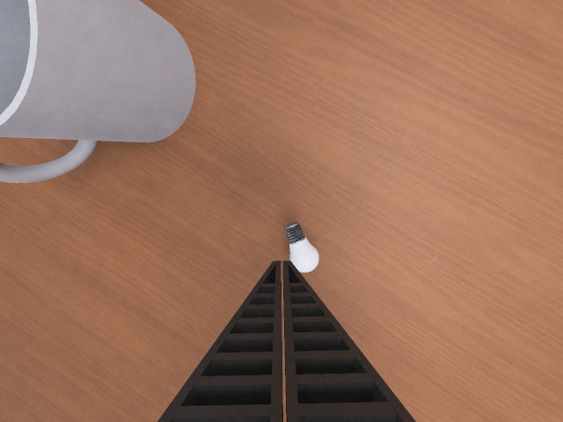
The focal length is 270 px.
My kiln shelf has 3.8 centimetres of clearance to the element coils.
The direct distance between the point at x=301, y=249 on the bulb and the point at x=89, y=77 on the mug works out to 13.9 centimetres.
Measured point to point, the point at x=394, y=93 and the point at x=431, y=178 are 5.6 centimetres apart.
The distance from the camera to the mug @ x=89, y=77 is 11.4 centimetres.
